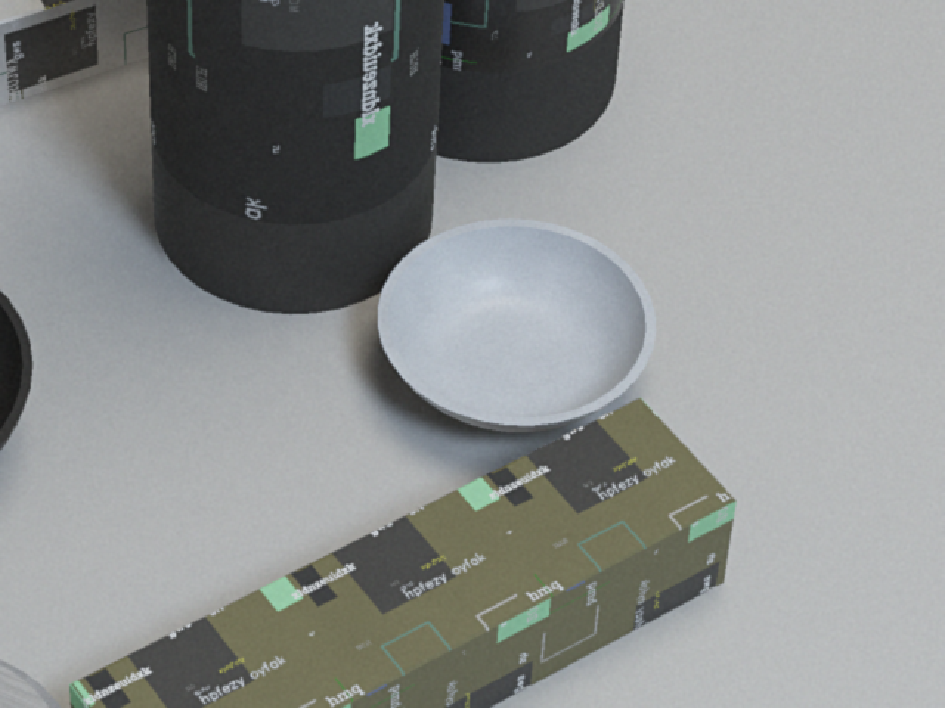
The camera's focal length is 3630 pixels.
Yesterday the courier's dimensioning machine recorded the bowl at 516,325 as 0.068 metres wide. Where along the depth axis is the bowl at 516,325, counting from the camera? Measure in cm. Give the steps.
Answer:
Actual size = 6.8 cm (as stated)
Opposite edges: (378, 325), (654, 325)
Apparent size = 654 - 378 = 276 px
Distance from the camera = focal length * actual size / apparent size = 3630 * 6.8 / 276 = 89.4 cm
